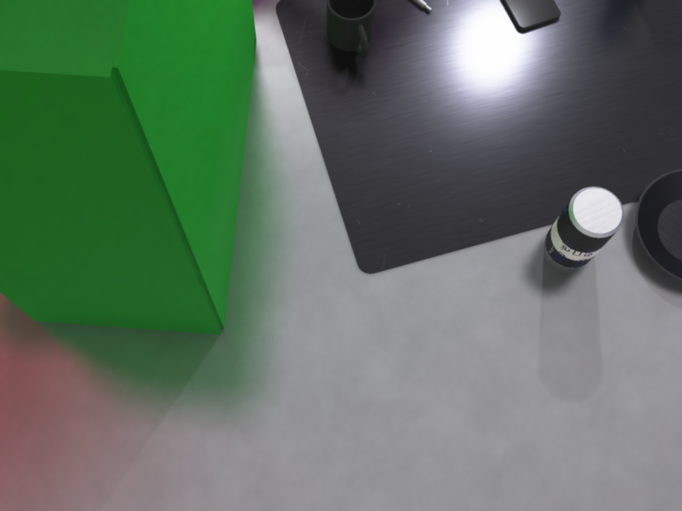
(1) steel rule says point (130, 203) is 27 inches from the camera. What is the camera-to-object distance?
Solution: 27 inches
